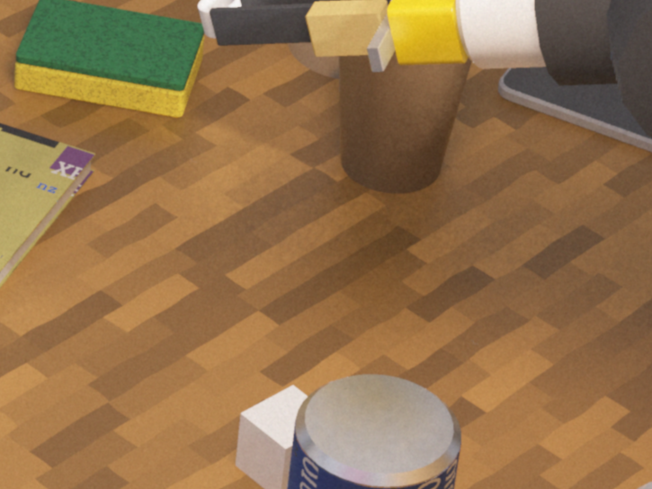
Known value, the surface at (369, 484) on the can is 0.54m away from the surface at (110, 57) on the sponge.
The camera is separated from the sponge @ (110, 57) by 2.2m.
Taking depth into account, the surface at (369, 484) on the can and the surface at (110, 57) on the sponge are 0.54m apart.
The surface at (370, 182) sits 2.16m from the camera.
